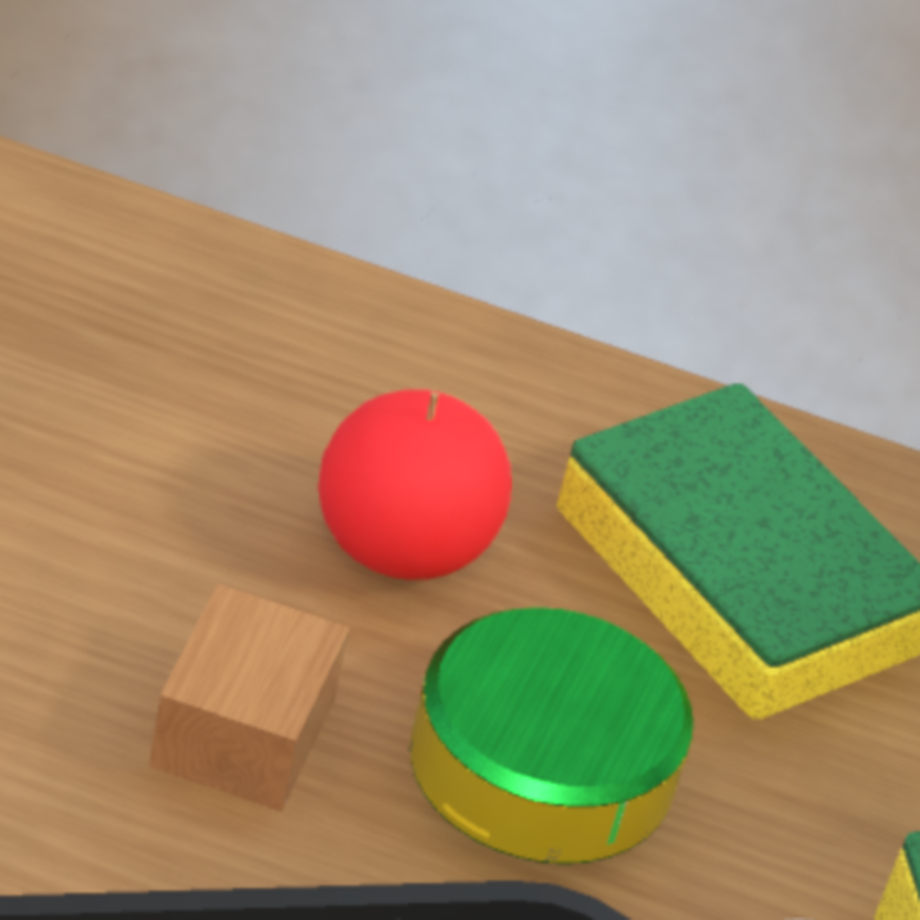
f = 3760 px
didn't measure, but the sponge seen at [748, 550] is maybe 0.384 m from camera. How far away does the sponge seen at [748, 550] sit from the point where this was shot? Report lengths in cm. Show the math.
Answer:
Physical span ~ 11.8 cm
Edge pixels: (625, 423), (868, 673)
Span in pixels = sqrt((868 - 625)**2 + (673 - 423)**2) = 349 px
Distance = focal length * physical span / span in pixels = 3760 * 11.8 / 349 = 127.1 cm
